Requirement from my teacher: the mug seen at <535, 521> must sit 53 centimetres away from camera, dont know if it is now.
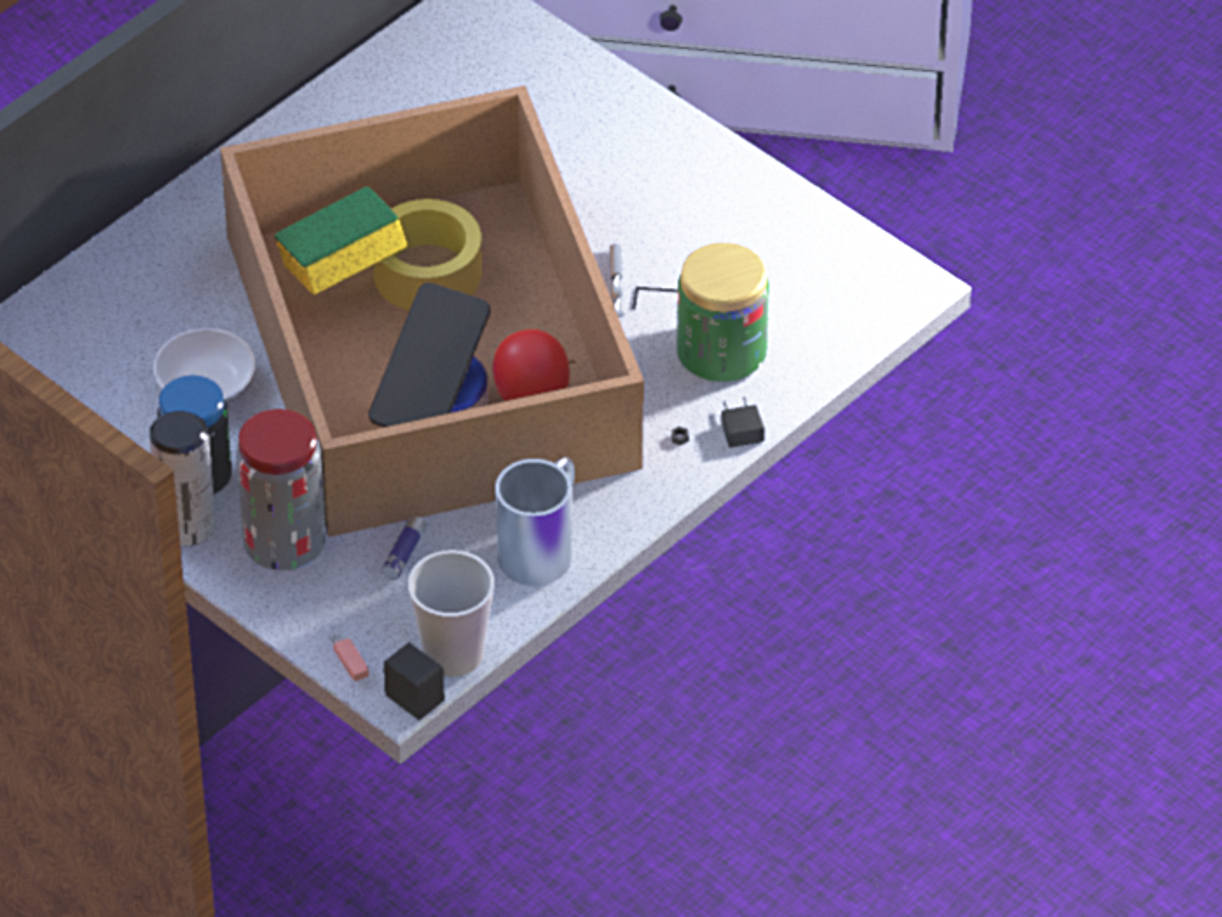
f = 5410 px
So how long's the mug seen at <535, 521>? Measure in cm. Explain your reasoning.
Distance: about 489.2 cm
Edges: (535, 460), (535, 586)
Size in the image = 586 - 460 = 126 px
Actual size = distance * size in the image / focal length = 489.2 * 126 / 5410 = 11.4 cm
